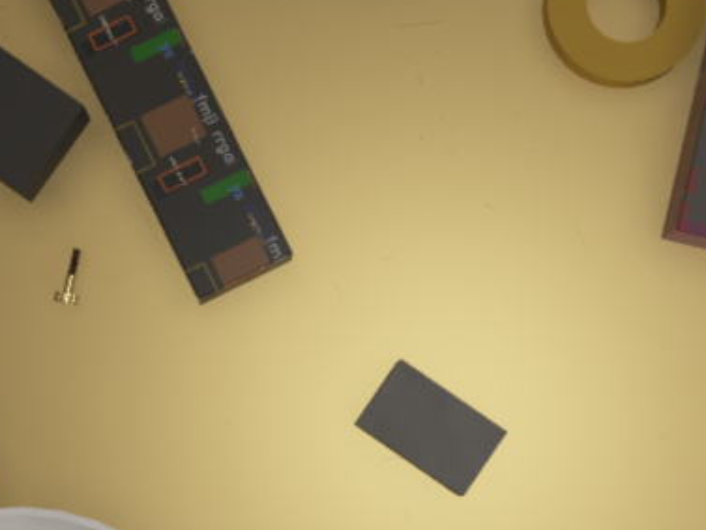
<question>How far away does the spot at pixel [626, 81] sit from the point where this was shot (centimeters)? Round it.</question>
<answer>103 centimetres</answer>
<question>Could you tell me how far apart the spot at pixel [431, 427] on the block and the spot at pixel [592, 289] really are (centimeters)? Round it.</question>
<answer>9 centimetres</answer>
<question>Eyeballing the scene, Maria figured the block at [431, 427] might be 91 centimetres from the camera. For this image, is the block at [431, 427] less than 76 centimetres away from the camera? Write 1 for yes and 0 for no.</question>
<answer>0</answer>
